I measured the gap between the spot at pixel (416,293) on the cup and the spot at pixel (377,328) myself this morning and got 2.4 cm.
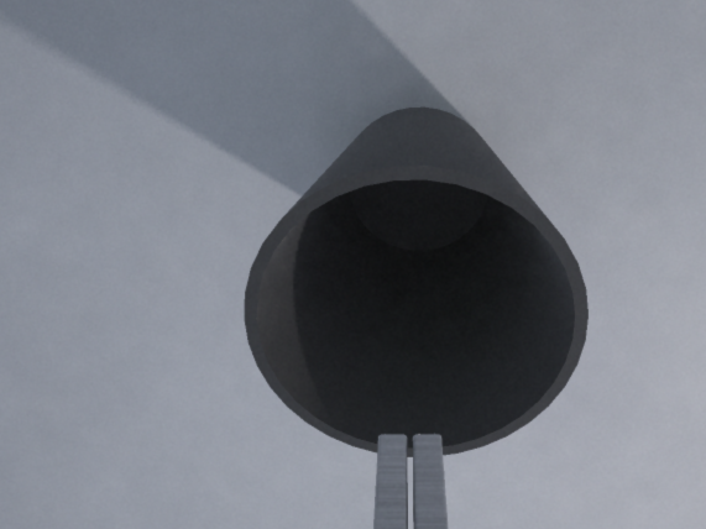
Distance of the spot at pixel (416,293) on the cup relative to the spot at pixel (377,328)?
2.4 cm
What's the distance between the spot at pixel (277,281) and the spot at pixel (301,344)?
about 2.1 cm
